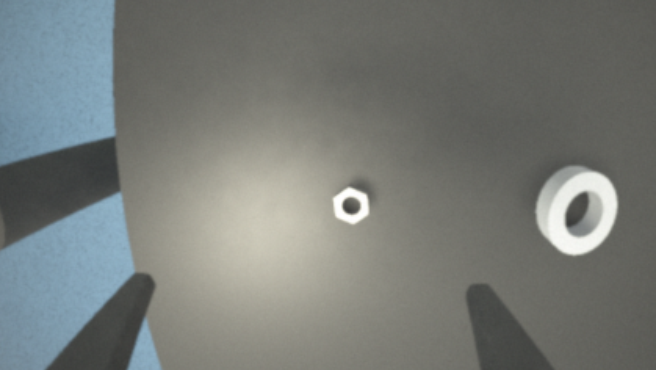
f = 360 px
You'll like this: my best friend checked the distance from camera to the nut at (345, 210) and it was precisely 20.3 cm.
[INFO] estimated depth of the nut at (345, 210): 20.3 cm
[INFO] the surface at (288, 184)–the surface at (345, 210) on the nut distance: 3.6 cm
